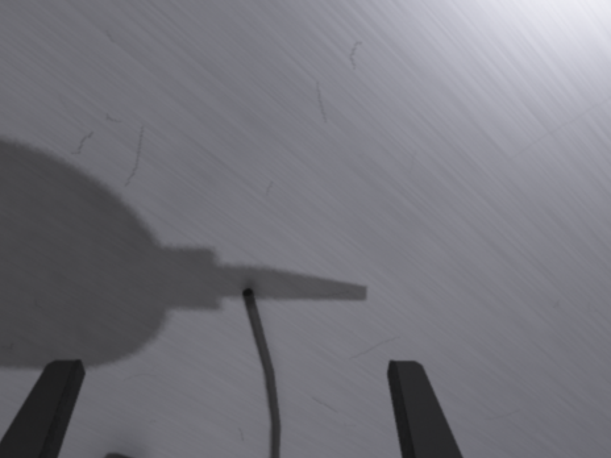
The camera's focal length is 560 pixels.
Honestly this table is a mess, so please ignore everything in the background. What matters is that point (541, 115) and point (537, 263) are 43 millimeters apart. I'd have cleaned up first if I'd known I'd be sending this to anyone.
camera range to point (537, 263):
144 millimeters
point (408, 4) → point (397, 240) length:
58 millimeters
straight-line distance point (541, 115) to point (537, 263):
43 millimeters
